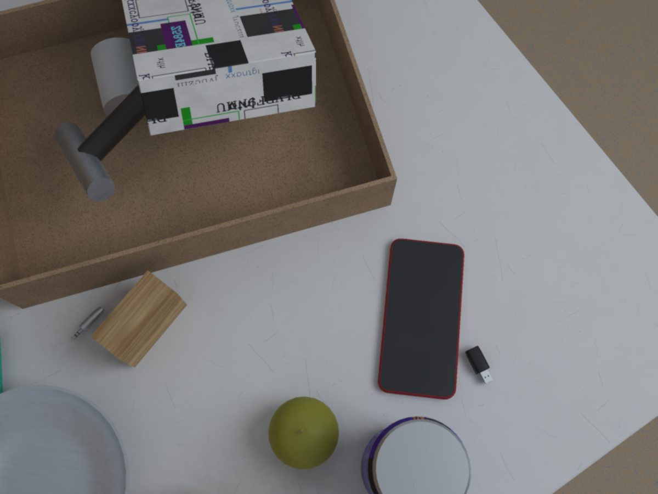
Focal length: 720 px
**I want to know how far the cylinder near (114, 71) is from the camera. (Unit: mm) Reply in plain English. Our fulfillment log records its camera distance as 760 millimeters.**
The depth is 760 millimeters.

